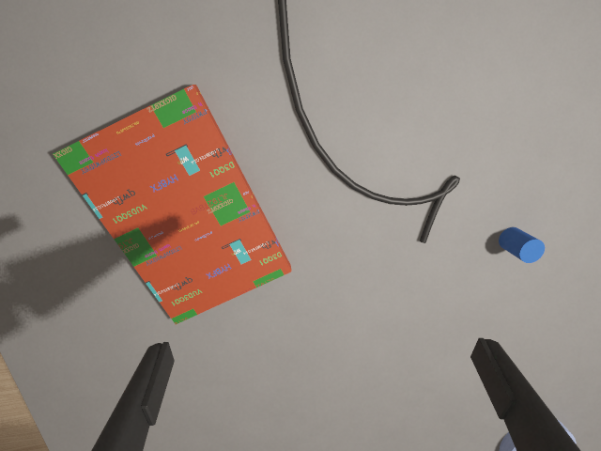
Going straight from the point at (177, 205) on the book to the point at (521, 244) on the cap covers 12 inches.
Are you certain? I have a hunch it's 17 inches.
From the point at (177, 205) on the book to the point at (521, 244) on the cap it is 12 inches.
